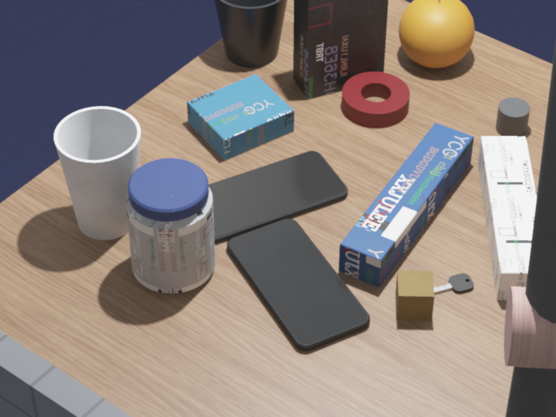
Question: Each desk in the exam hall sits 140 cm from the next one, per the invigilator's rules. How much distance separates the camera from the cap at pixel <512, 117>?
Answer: 149.4 cm from the camera.

